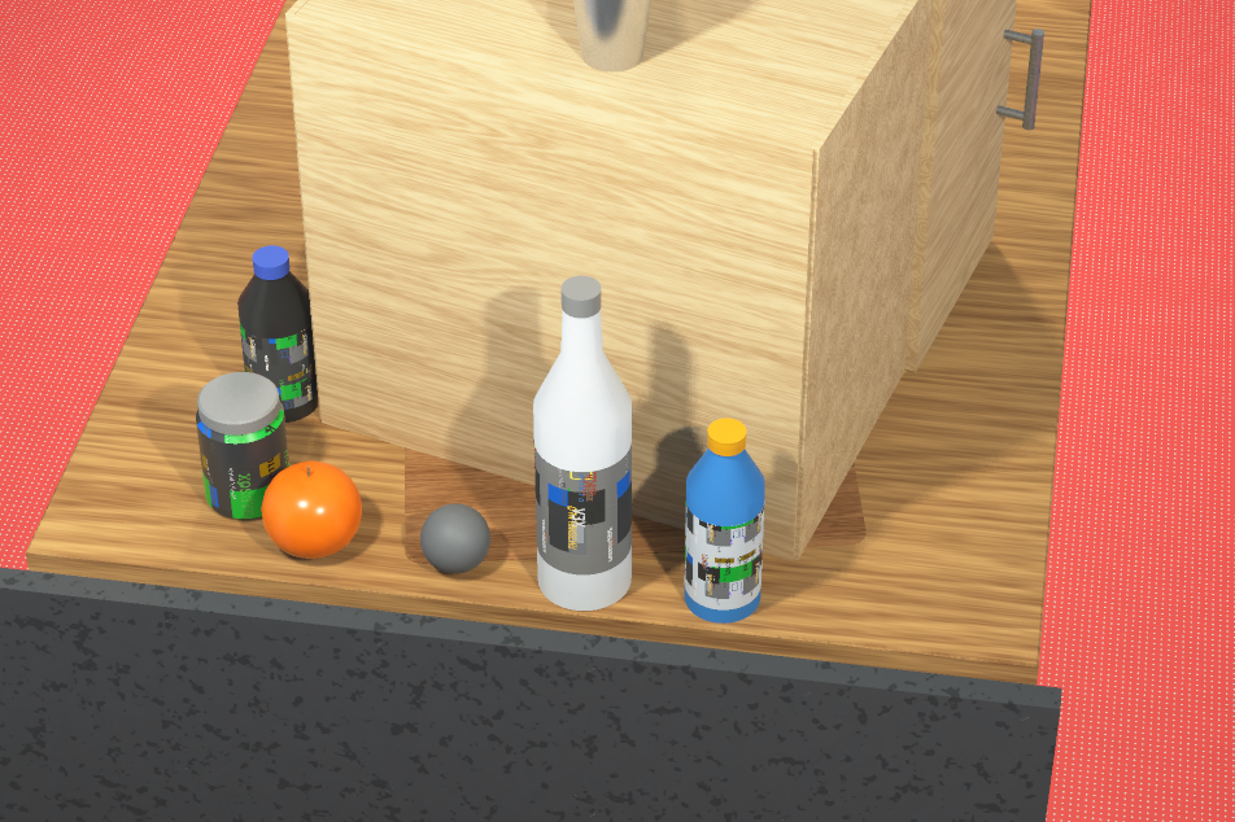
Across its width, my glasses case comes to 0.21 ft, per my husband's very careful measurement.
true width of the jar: 0.2 ft
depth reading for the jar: 7.8 ft
